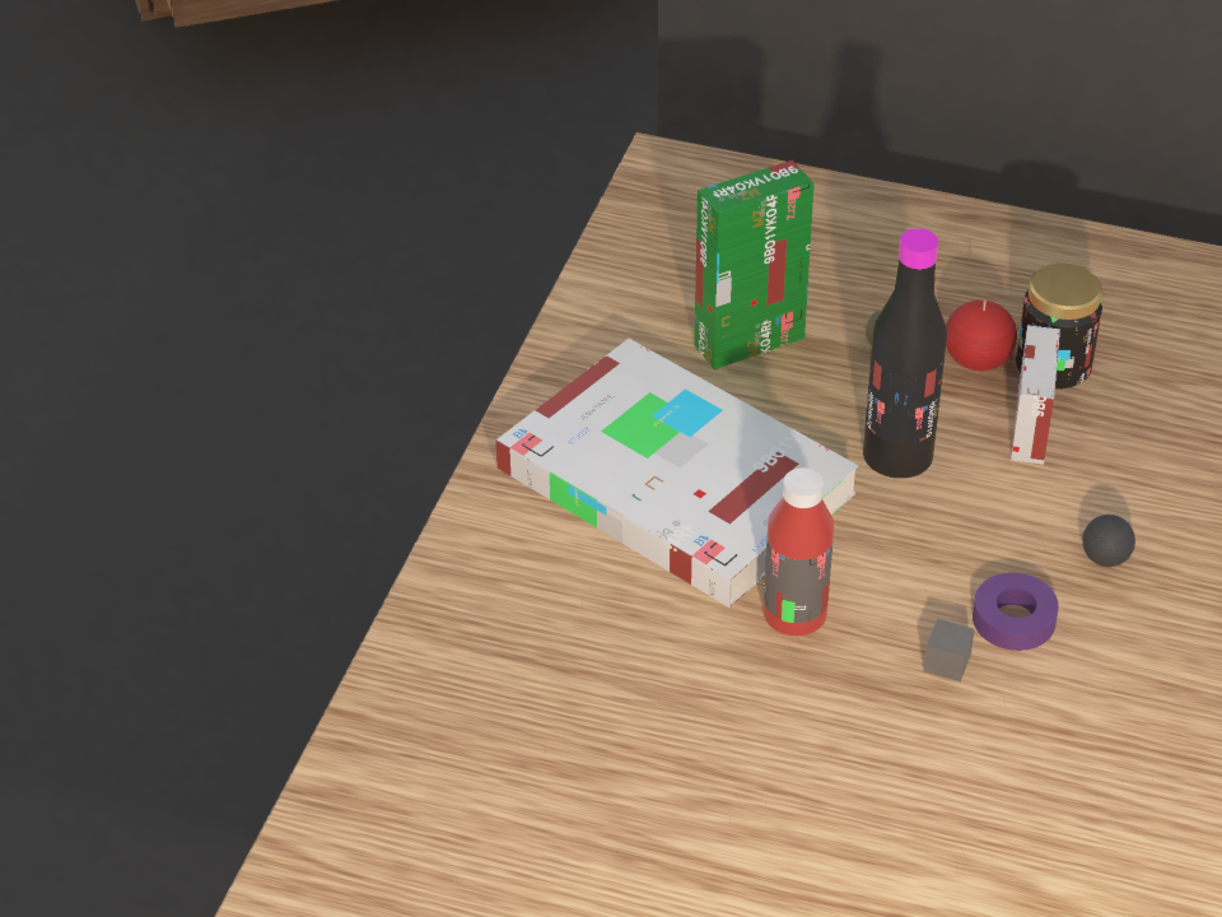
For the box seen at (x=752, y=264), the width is 0.1 meters.
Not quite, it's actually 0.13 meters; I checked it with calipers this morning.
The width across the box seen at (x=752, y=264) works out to 0.13 meters.
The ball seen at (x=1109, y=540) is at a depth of 2.51 meters.
